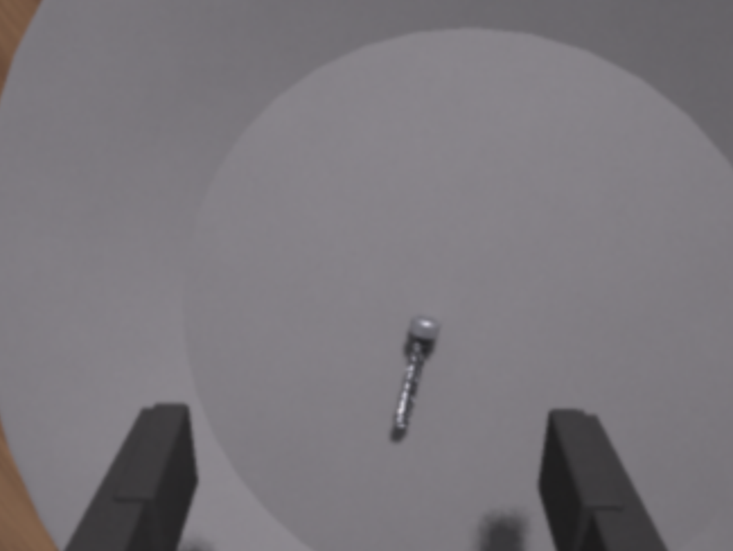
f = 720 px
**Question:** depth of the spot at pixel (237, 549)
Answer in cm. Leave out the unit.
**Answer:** 21.1

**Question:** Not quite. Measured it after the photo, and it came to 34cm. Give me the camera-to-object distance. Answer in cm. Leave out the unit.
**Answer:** 34

